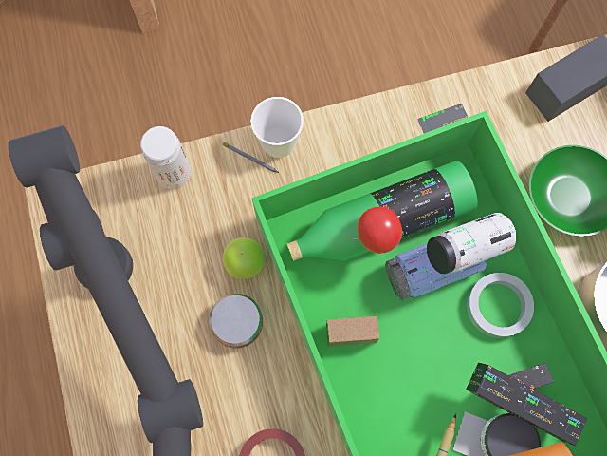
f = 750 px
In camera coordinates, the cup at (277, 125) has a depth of 52 in.
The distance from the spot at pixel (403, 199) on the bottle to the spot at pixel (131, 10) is 60 in.
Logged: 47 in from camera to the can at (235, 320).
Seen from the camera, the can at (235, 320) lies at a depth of 47 in.
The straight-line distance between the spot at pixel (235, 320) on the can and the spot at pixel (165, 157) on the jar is 11 in.
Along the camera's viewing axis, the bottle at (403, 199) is 47 in out.
